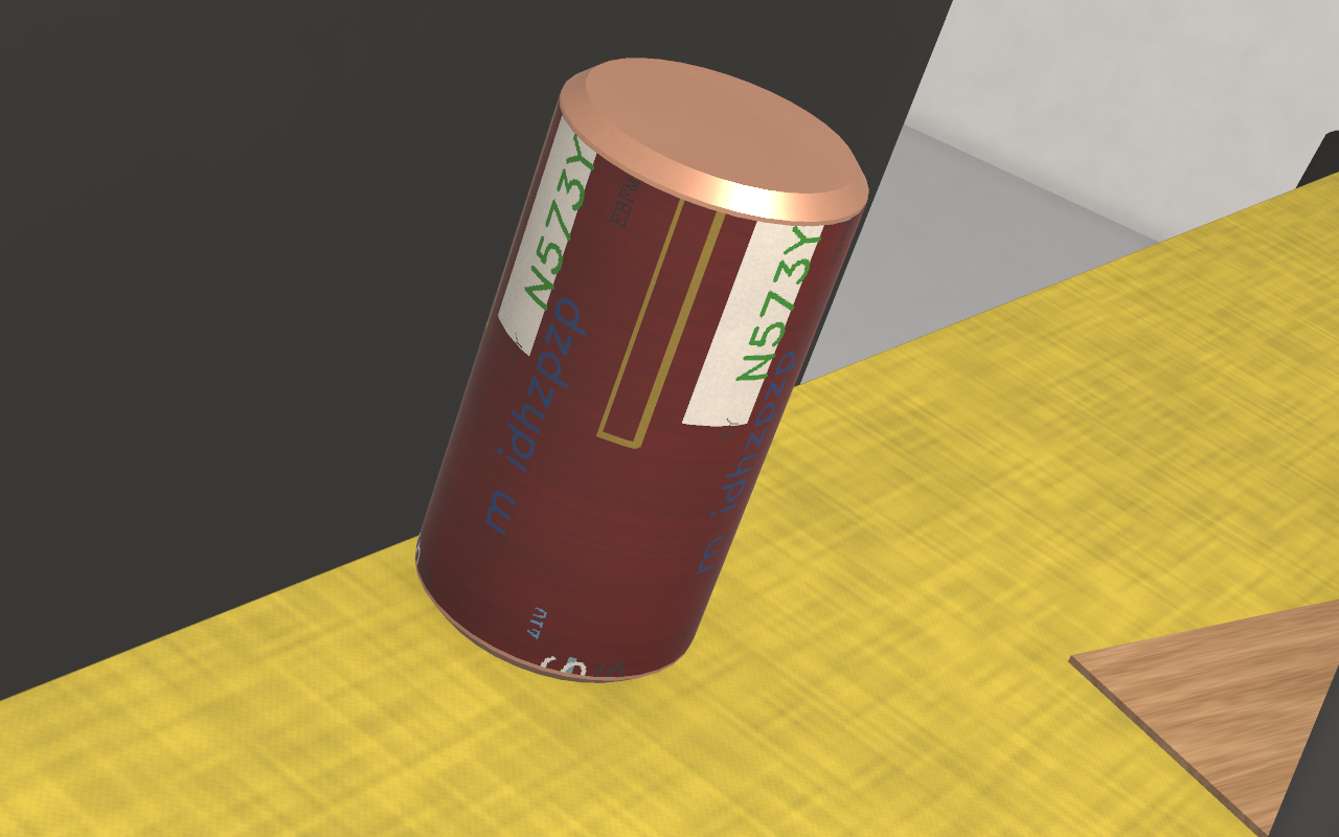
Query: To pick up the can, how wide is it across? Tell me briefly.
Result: Looks like 64 mm.
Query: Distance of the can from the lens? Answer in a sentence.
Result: I'd say 457 mm.
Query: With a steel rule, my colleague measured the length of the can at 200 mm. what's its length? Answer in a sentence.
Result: It's 200 mm long.
